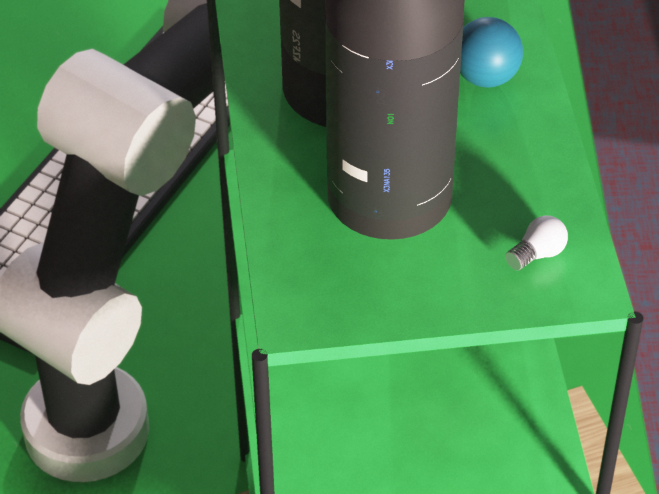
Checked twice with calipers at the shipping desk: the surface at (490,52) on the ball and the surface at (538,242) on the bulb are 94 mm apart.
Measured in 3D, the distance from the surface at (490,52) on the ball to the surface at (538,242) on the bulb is 94 mm.
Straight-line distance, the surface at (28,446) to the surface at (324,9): 490 mm.
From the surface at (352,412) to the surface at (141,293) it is 418 mm.
